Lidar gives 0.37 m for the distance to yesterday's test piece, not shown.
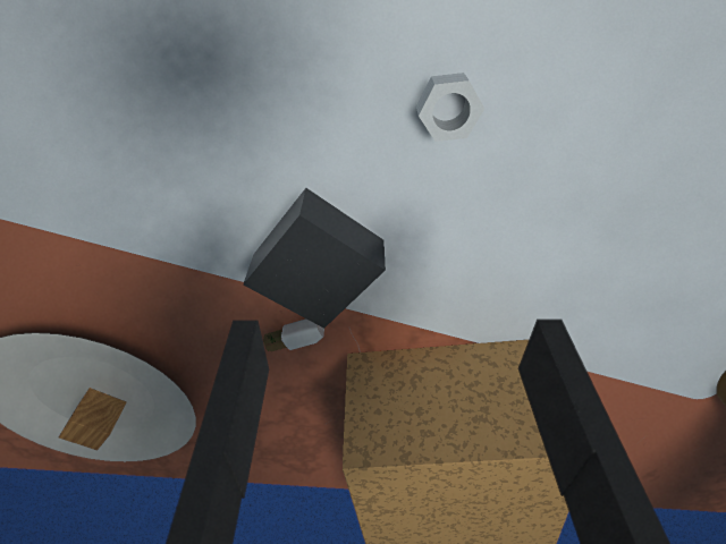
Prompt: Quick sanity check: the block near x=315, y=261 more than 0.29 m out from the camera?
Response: nope

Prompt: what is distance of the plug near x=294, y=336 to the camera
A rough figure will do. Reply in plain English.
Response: Approximately 0.29 m.

